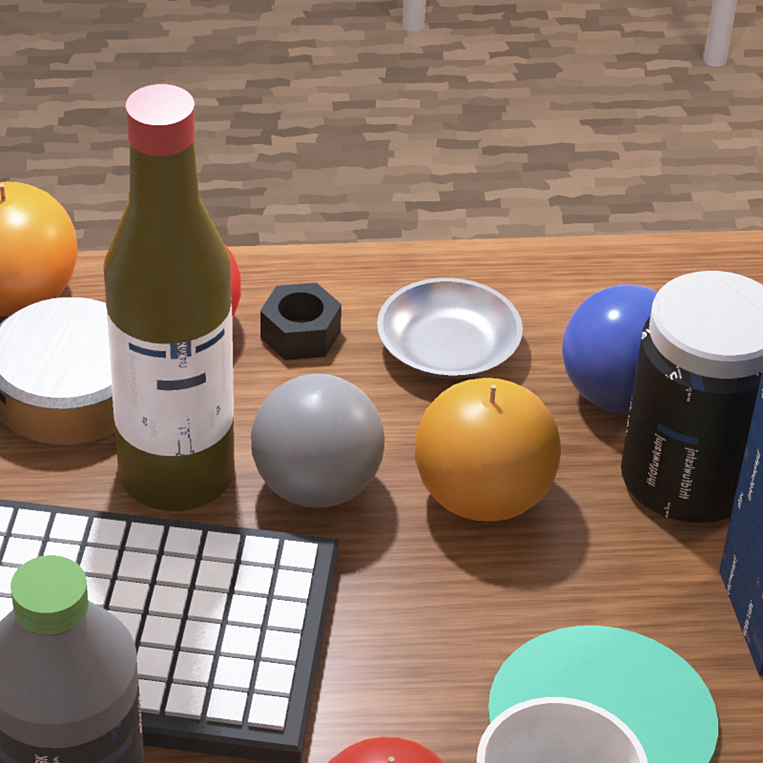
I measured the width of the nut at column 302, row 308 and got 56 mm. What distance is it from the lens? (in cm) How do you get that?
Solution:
Actual span ≈ 5.6 cm (your figure)
Endpoints: (260, 324), (340, 318)
Span in the image = √((340 − 260)² + (324 − 318)²) = 80 px
Focal length ≈ 2150 px
Distance from the camera = focal length × actual span ÷ span in the image = 2150 × 5.6 ÷ 80 = 150.5 cm
